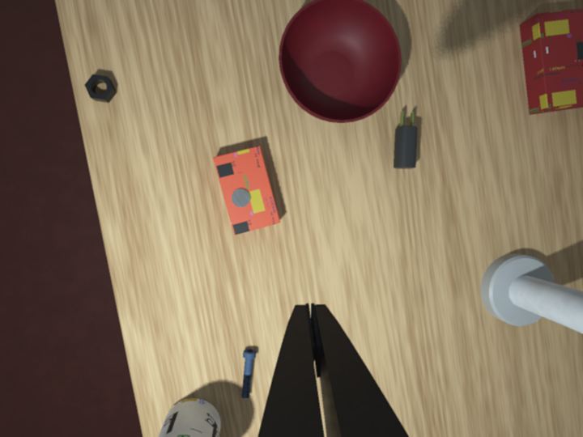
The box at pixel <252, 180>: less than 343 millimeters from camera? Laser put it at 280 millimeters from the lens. yep
